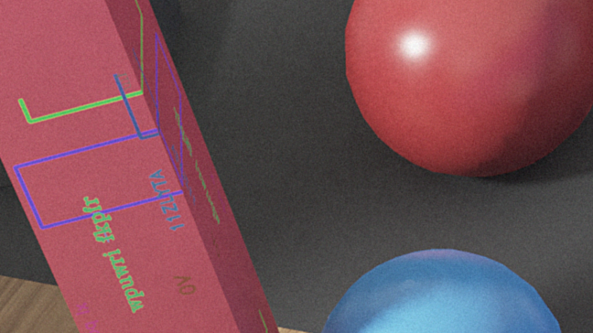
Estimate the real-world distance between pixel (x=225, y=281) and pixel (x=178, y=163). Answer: ~1.5 in
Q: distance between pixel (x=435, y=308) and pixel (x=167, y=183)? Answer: ~3.2 in
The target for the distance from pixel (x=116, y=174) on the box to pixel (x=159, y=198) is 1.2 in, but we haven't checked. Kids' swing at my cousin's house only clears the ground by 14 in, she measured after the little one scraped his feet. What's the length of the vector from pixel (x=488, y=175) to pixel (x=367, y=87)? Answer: ~1.8 in
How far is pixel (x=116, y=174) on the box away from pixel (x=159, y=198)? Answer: ~0.5 in
